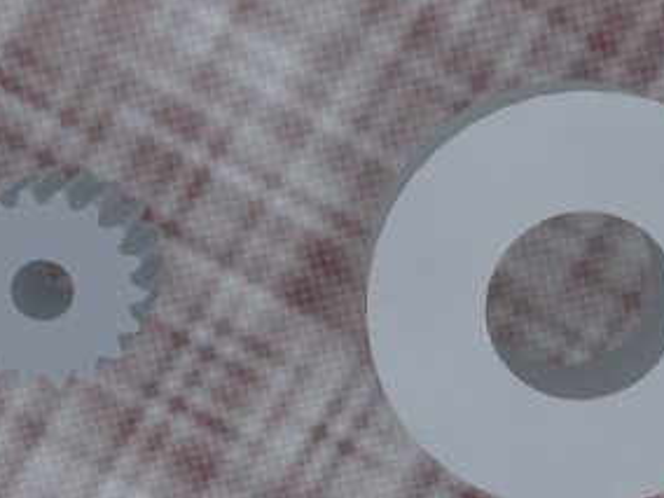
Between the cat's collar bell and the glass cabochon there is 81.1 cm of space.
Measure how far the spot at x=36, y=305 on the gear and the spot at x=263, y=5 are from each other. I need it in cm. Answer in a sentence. That's roughly 6.2 cm.
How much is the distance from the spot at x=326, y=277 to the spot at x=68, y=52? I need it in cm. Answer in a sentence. It comes to 5.9 cm.
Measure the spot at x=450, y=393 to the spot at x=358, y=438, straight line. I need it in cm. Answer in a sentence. The distance is about 2.8 cm.
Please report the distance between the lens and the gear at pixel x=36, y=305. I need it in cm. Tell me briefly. Around 22 cm.
